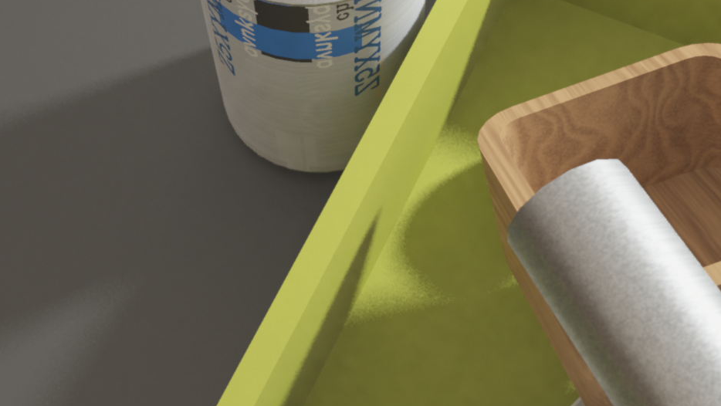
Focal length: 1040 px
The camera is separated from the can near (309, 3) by 0.288 m.
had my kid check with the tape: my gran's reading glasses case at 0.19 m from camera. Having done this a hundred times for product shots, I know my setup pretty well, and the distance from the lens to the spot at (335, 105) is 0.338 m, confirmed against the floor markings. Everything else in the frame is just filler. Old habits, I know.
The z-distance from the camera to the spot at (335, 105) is 0.338 m.
